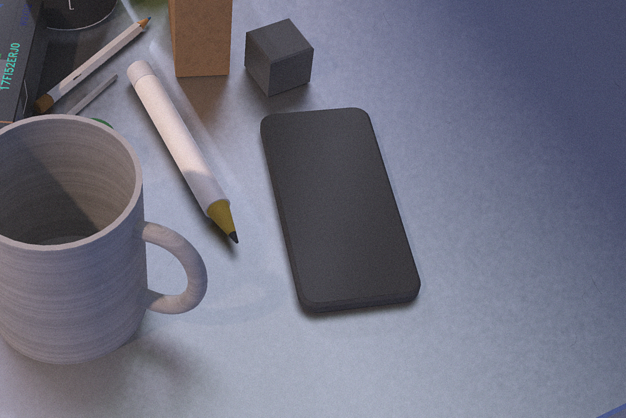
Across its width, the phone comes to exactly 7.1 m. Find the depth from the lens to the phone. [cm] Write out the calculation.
7.1 m can't be right, so I'll go by the picture.
Actual span ≈ 7.1 cm
Edges: (280, 221), (393, 195)
Span in the image = √((393 − 280)² + (221 − 195)²) = 116 px
Focal length ≈ 1090 px
Depth = focal length × actual span / span in the image = 1090 × 7.1 / 116 = 66.7 cm
